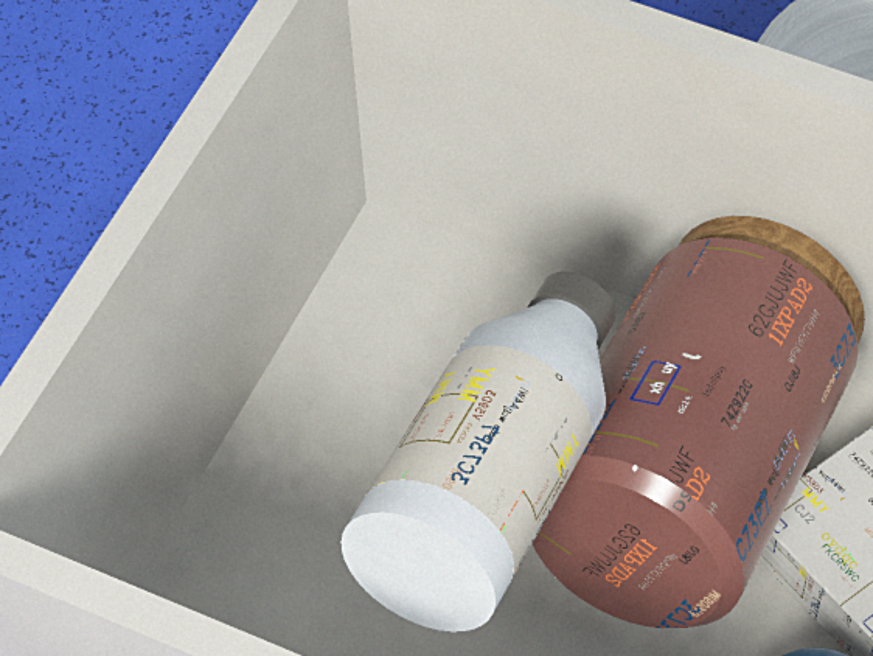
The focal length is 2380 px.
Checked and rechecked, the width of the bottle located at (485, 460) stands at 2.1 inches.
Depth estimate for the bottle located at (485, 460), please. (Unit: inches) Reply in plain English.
The z-distance from the camera to the bottle located at (485, 460) is 30 inches.
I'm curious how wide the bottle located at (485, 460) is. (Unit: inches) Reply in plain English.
The span of the bottle located at (485, 460) from edge to edge is 2.1 inches.
